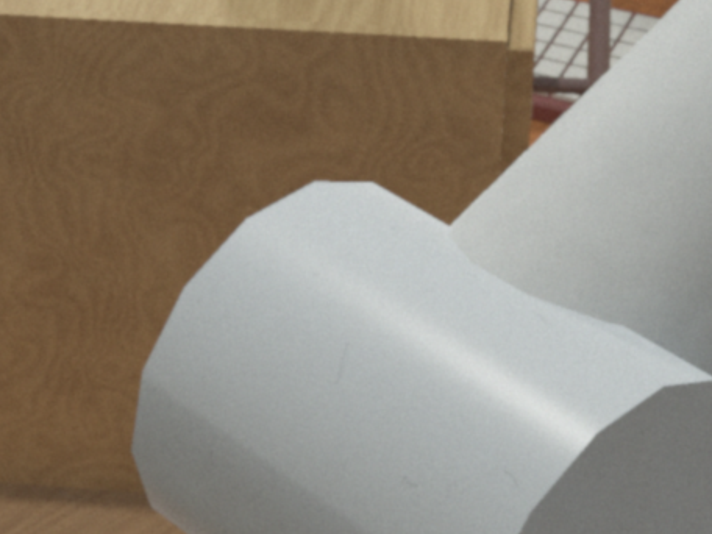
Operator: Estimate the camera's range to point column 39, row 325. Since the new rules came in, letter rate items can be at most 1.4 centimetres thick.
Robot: around 104.6 centimetres
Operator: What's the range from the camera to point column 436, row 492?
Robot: around 47.5 centimetres
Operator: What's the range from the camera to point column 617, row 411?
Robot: around 47.3 centimetres
